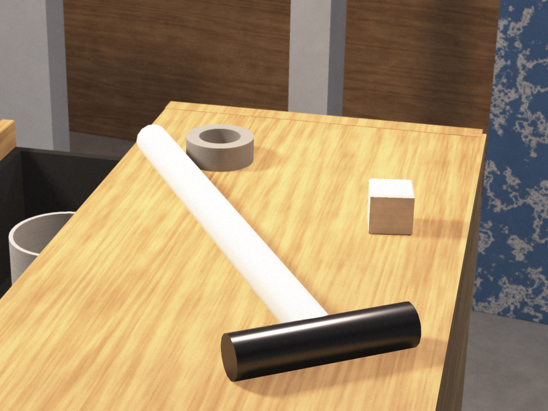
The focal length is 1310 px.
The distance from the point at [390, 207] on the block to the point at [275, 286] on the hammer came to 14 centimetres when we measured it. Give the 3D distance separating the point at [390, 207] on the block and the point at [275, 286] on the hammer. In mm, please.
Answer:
140 mm
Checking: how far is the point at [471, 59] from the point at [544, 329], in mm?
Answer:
962 mm
